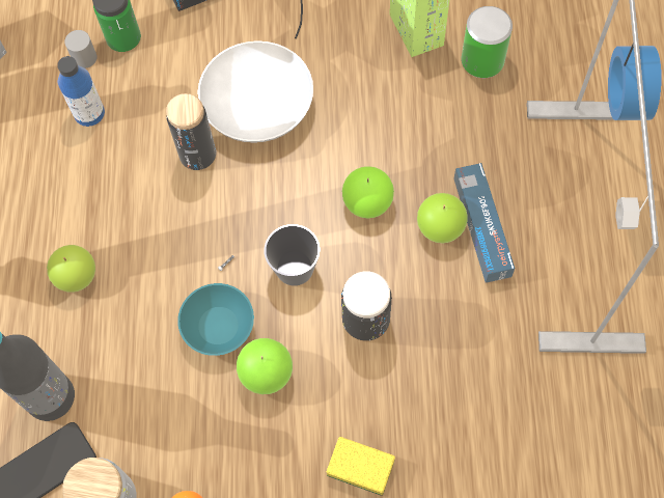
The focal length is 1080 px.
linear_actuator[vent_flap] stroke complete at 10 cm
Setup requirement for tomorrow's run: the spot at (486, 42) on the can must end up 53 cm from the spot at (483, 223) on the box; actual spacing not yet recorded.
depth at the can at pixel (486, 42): 173 cm.
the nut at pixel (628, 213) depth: 136 cm.
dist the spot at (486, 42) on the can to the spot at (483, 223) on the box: 30 cm.
